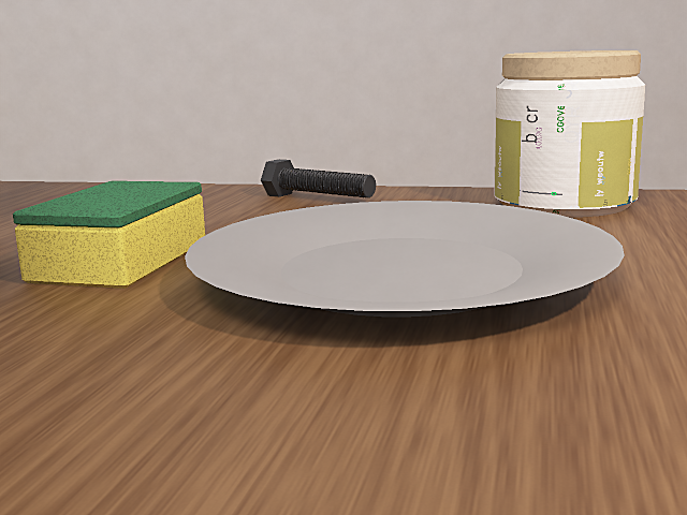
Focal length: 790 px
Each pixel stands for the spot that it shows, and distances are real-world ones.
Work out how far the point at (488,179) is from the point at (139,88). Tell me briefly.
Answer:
approx 55 inches
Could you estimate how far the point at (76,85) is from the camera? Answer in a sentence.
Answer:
The point at (76,85) sits about 115.3 inches away.
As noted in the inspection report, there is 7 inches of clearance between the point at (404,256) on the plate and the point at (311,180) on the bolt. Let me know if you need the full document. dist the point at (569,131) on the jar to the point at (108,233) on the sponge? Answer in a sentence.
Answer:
It comes to 10.4 inches.
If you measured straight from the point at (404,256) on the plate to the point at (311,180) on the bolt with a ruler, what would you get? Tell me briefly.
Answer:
From what you told me, 7 inches.
